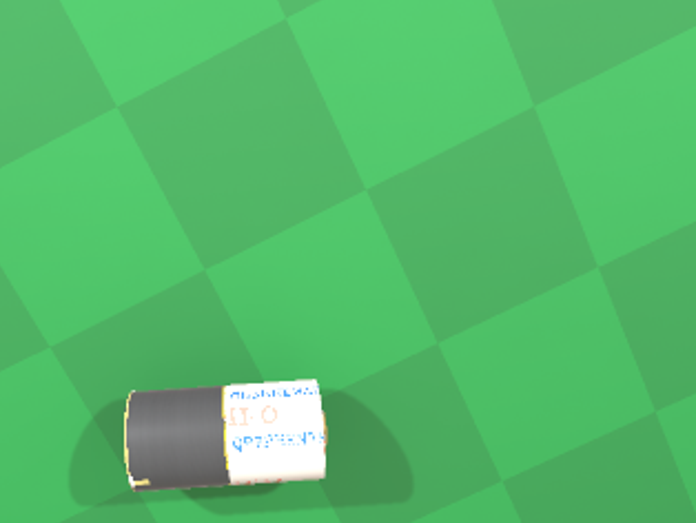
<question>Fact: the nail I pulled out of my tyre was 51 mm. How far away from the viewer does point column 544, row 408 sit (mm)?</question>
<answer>The z-distance from the camera to point column 544, row 408 is 221 mm.</answer>
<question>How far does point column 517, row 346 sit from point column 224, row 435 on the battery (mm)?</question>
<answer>Point column 224, row 435 on the battery and point column 517, row 346 are 86 mm apart.</answer>
